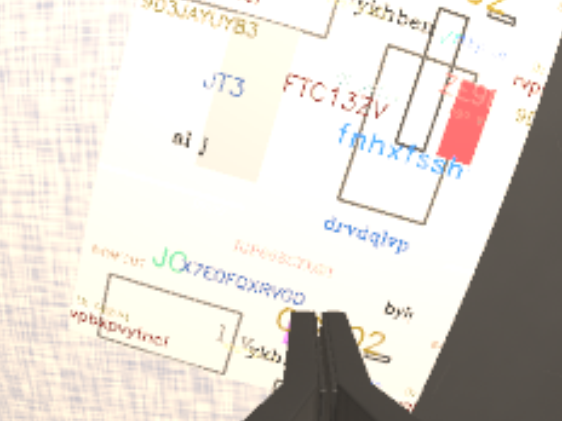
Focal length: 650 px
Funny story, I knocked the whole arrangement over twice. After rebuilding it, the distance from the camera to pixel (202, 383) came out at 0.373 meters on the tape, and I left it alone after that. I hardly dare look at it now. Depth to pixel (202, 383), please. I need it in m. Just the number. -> 0.373
